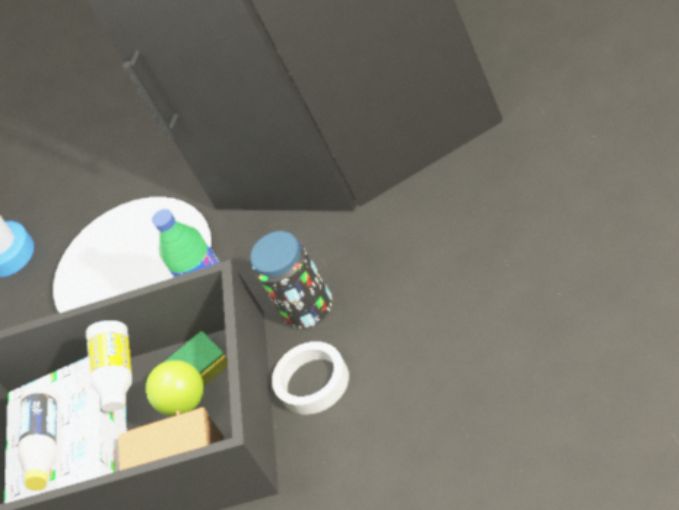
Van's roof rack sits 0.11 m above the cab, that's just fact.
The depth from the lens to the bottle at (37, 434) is 2.33 m.
